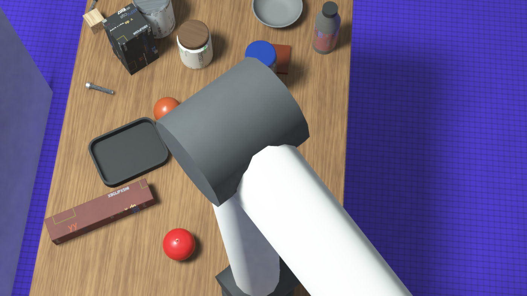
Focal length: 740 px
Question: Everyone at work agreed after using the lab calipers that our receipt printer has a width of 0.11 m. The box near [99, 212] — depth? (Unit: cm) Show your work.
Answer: True size ≈ 5.4 cm
Endpoints: (94, 198), (105, 225)
Size in pixels = √((105 - 94)² + (225 - 198)²) = 29 px
Depth = focal length × true size / size in pixels = 740 × 5.4 / 29 = 137.8 cm
